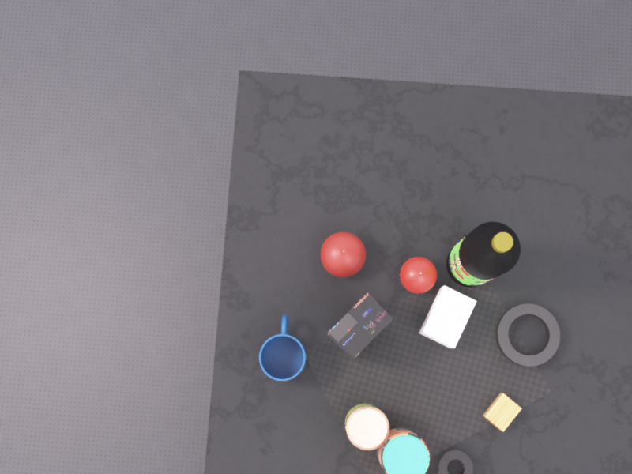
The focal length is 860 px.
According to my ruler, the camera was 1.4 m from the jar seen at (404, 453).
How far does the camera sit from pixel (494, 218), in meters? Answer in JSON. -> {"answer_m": 1.58}
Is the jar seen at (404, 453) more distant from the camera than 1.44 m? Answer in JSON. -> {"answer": false}
